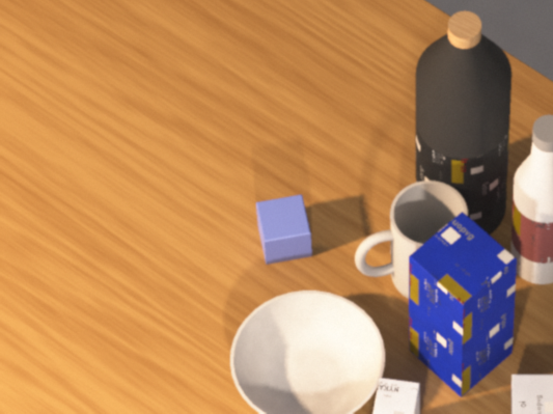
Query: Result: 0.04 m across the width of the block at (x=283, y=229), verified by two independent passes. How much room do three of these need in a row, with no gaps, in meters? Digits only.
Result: 0.12
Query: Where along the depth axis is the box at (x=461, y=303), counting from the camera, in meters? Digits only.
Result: 2.49
